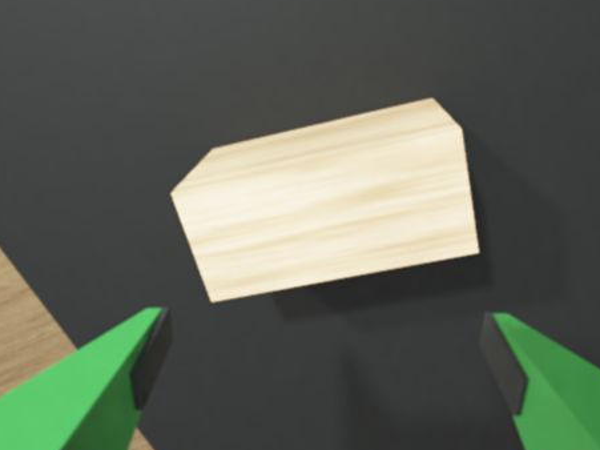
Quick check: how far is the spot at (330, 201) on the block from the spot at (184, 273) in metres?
Around 0.117 m.

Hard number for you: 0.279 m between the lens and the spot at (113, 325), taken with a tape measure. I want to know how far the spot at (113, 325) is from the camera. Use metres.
0.279 m.

